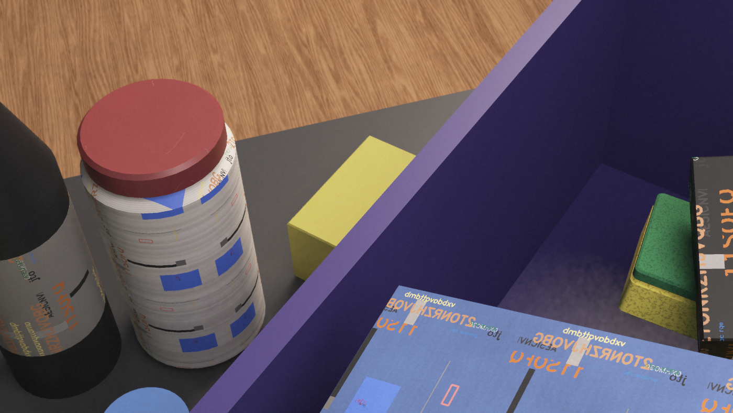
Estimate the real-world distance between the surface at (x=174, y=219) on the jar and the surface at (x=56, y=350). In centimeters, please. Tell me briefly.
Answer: Around 11 centimetres.
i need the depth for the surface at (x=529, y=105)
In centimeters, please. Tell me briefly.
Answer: Somewhere near 49 centimetres.
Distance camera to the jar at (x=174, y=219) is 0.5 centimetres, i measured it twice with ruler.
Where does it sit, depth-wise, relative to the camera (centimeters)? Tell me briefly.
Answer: 0.5 centimetres can't be right. It looks like about 48 centimetres.
